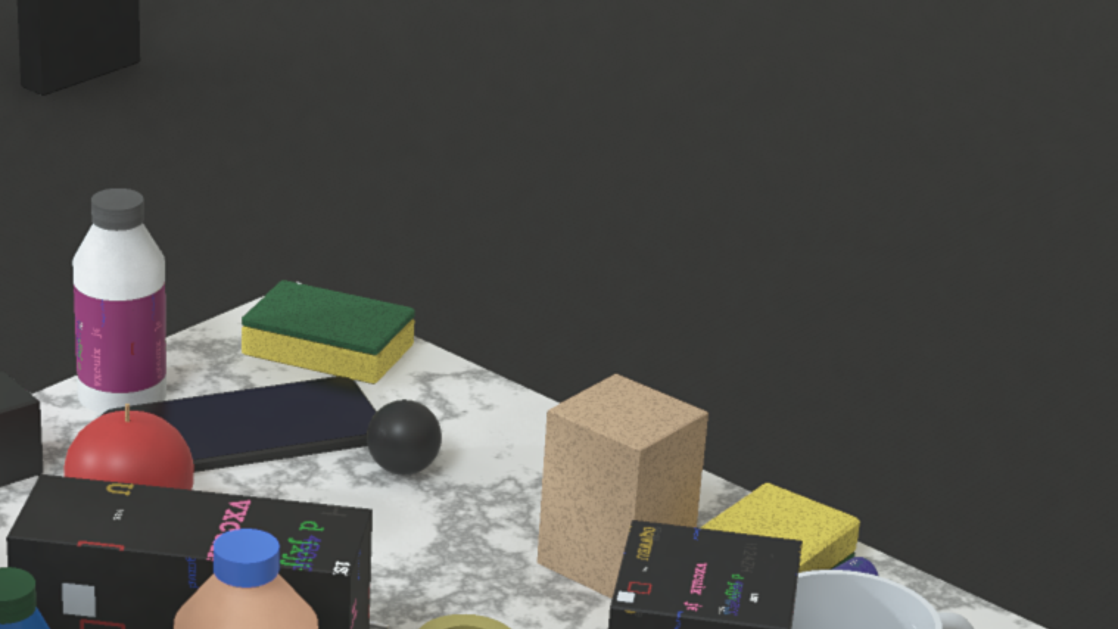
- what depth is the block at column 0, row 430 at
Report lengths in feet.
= 5.3
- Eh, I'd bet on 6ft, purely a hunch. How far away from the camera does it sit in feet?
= 5.3
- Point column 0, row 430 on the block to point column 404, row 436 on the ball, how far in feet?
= 0.7
